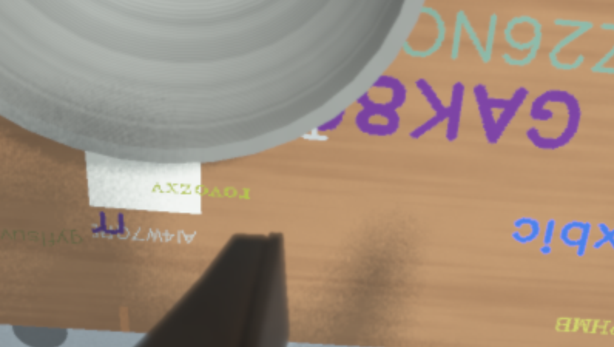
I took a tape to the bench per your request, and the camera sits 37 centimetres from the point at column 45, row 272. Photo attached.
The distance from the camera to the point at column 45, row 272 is 37 centimetres.
